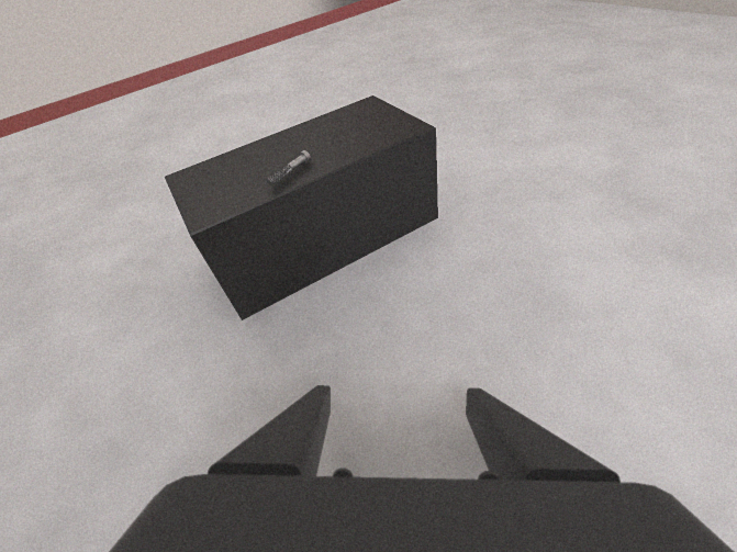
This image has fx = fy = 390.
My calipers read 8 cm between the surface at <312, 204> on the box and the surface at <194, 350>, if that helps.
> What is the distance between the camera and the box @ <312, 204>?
16 cm
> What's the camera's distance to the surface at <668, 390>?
12.9 cm
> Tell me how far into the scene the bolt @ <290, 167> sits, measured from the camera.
15.7 cm
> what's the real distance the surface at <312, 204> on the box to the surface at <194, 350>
8 cm
